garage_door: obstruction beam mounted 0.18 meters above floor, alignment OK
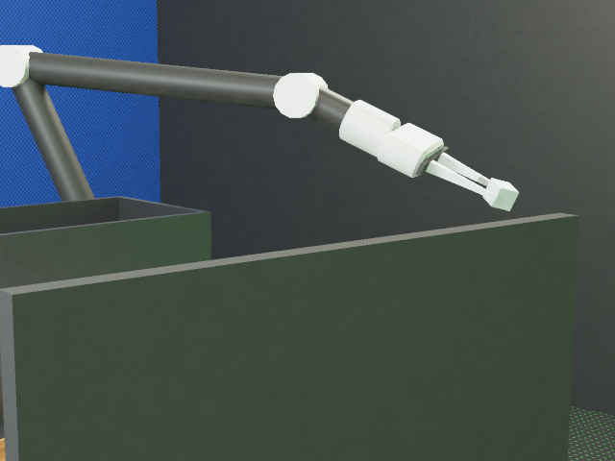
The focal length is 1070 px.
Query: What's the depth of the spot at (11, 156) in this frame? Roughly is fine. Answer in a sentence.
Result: Seen from the camera, the spot at (11, 156) lies at a depth of 4.58 meters.
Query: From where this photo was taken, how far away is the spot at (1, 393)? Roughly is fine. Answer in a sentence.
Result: The z-distance from the camera to the spot at (1, 393) is 1.12 meters.
